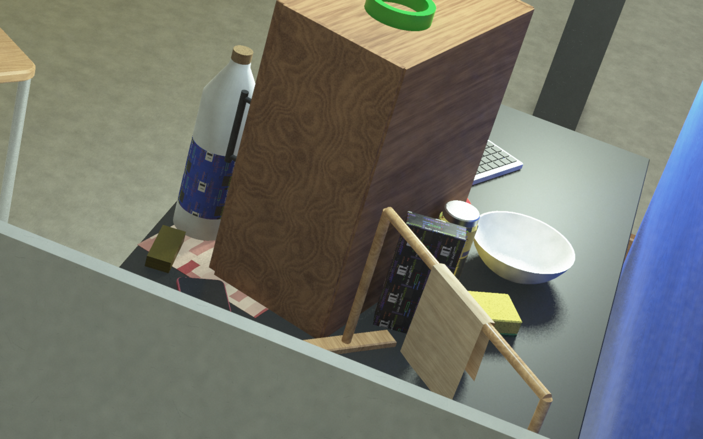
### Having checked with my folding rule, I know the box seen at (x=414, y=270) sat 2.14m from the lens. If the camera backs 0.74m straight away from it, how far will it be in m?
2.88m

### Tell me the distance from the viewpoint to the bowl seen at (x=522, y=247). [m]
2.48m

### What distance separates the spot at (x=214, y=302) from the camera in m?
2.12m

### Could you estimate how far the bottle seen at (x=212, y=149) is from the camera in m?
2.18m

